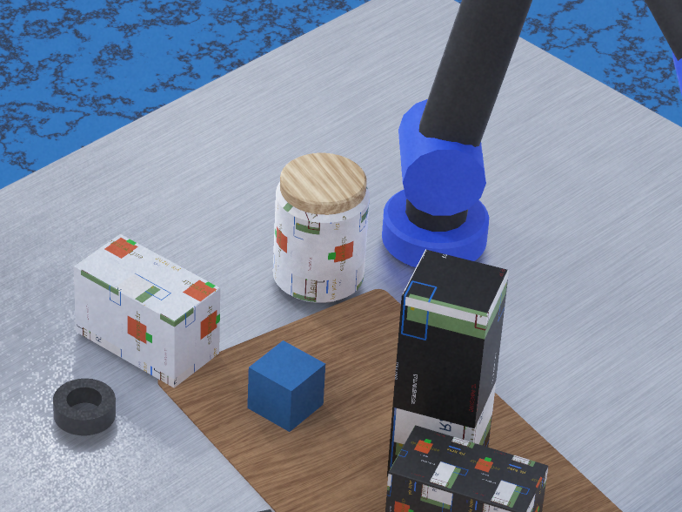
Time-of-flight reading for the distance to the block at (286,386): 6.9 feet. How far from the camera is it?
6.9 feet.
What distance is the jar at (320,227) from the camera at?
About 7.2 feet.
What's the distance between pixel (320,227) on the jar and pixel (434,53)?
About 1.5 feet.
